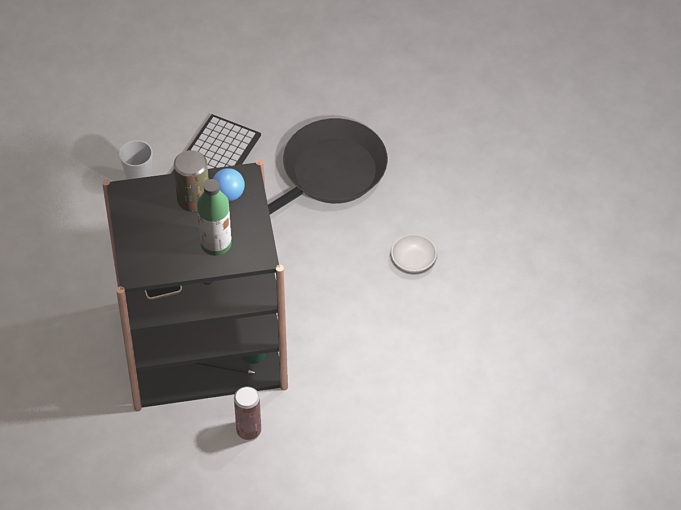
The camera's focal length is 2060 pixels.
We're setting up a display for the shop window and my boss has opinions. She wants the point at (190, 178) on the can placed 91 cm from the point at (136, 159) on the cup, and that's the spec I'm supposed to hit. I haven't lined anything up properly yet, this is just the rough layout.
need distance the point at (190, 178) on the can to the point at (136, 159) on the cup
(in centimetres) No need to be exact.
69 cm

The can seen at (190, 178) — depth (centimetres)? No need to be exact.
405 cm

